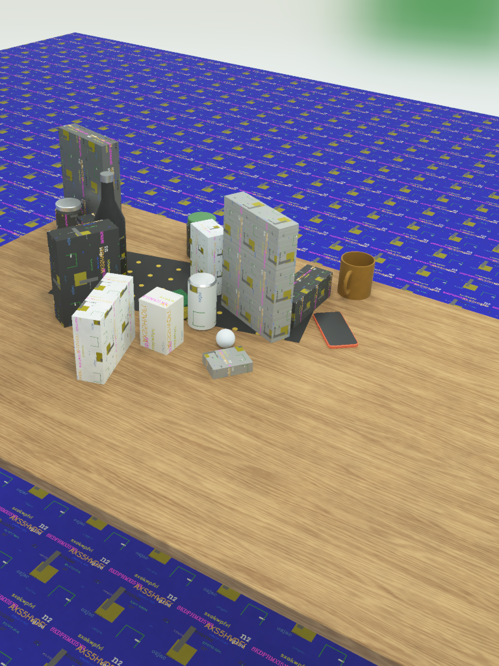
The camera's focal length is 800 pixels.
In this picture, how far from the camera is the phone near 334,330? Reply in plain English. The distance from the camera to the phone near 334,330 is 1.87 metres.
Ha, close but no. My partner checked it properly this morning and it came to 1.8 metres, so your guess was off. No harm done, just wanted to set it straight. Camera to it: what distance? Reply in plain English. Along the camera's viewing axis, the phone near 334,330 is 1.8 metres out.
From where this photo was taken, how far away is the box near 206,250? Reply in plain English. The scene depth at the box near 206,250 is 1.85 metres.
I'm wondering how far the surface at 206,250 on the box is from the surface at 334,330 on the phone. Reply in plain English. The direct distance between the surface at 334,330 on the phone and the surface at 206,250 on the box works out to 0.35 metres.
